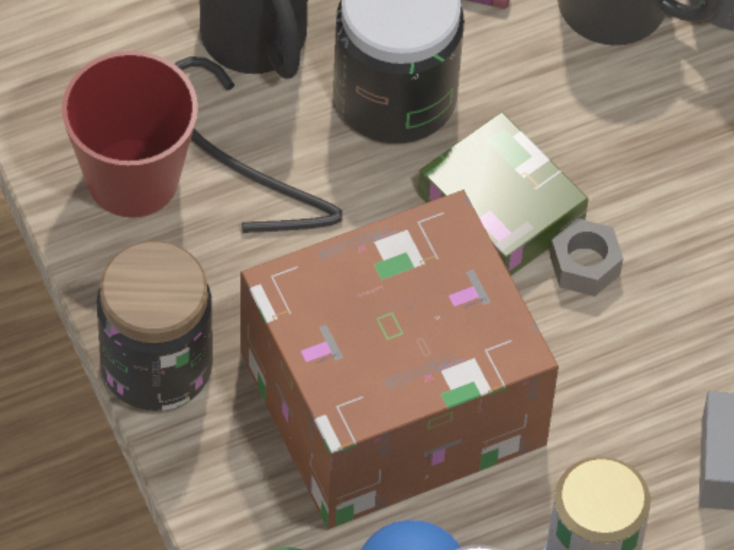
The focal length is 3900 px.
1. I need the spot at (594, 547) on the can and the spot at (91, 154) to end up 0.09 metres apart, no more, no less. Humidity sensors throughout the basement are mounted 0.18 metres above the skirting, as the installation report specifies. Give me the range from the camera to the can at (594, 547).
2.14 metres
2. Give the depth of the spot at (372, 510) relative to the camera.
2.28 metres
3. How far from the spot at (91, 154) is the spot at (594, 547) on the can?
0.4 metres
